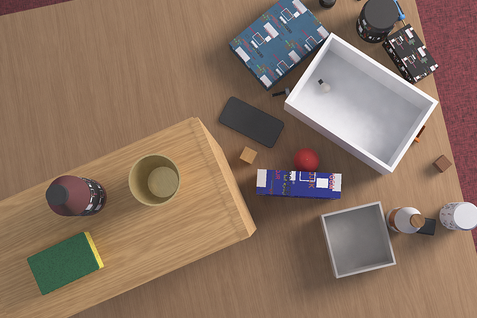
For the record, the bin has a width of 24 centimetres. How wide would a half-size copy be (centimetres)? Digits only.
12
